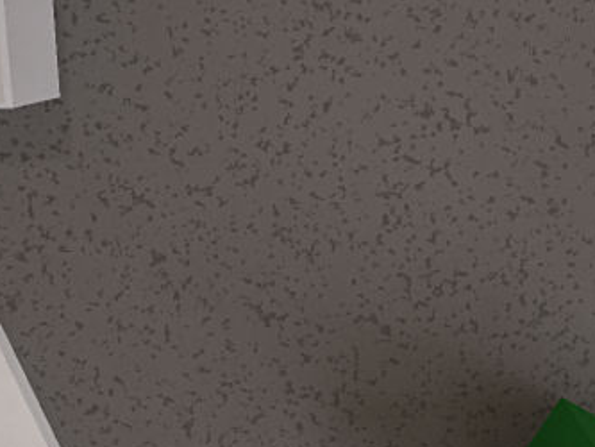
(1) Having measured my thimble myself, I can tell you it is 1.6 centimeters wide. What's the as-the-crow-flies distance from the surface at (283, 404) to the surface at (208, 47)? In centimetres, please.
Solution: 8.6 centimeters
